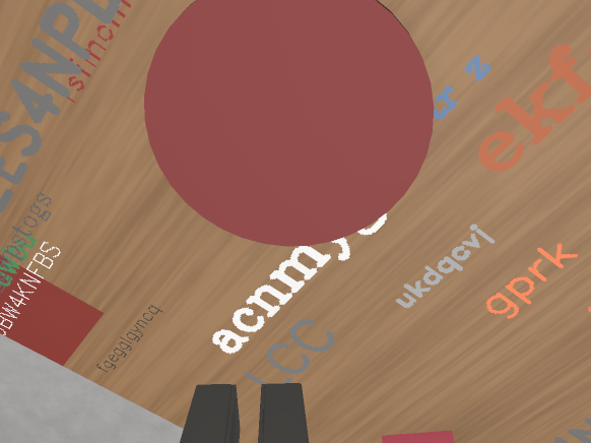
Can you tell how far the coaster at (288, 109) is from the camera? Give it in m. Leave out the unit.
0.199
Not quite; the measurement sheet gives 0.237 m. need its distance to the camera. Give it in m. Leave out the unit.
0.237
